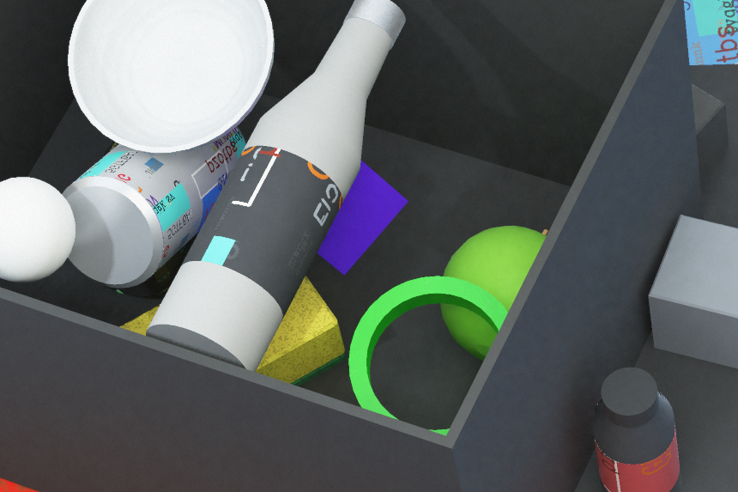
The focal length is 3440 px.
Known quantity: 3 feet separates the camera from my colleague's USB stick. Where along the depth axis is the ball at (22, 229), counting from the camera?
About 6 feet
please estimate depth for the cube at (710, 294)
About 6 feet
